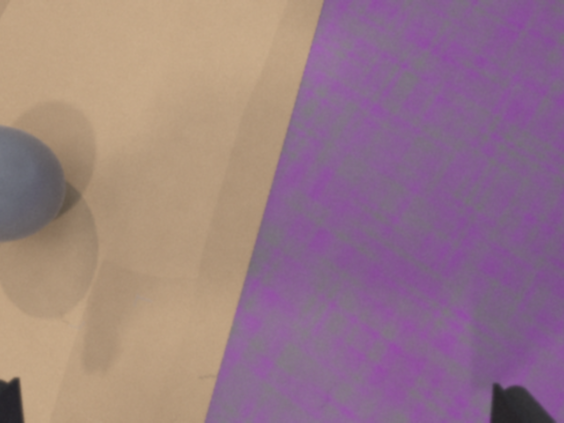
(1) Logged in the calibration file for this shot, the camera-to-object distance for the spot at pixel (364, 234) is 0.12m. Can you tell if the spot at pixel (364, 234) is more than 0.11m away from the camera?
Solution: Yes
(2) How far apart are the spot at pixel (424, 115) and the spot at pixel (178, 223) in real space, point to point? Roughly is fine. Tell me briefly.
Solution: I get 0.08m.
